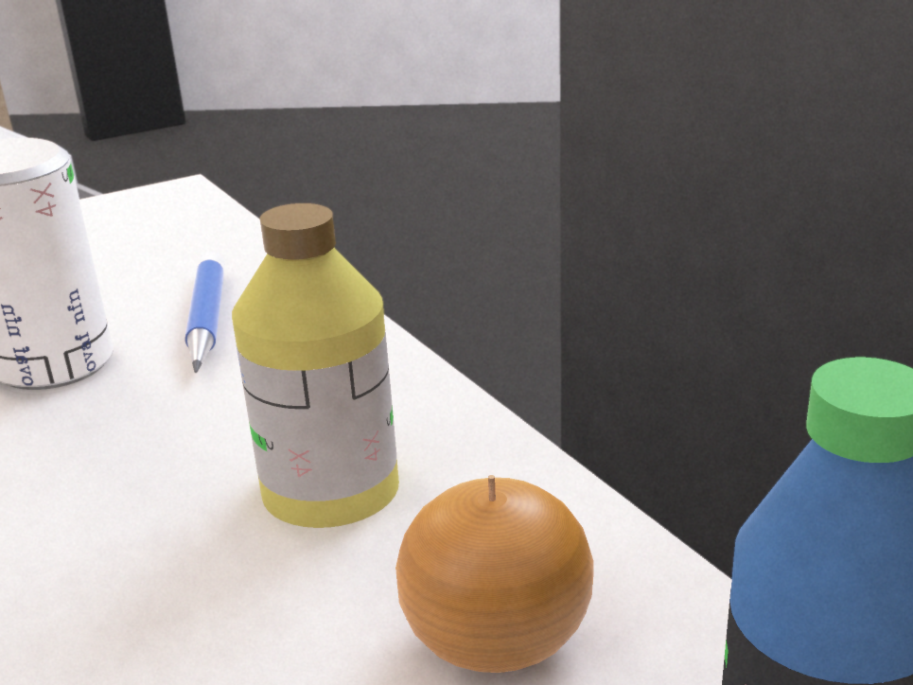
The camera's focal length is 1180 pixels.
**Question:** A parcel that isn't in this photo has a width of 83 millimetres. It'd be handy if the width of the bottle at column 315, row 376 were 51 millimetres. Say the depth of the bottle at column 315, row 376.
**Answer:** roughly 499 millimetres

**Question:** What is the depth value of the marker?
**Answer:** roughly 696 millimetres

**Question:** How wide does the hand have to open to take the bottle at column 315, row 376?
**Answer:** roughly 63 millimetres

